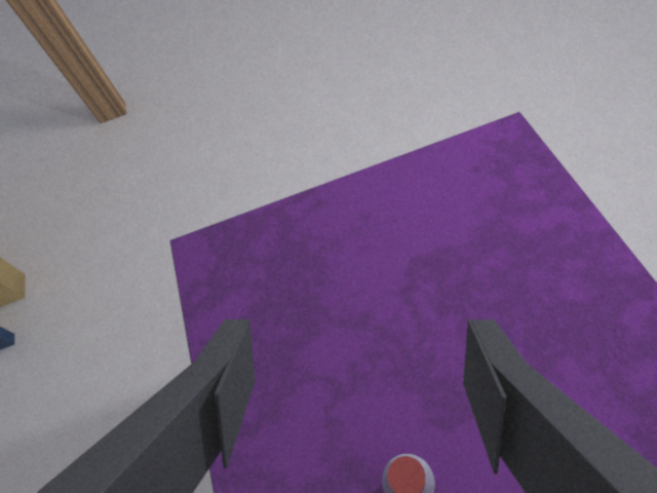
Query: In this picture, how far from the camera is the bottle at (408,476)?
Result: 15.6in.
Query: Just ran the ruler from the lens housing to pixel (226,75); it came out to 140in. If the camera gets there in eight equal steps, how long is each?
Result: 17.5in.
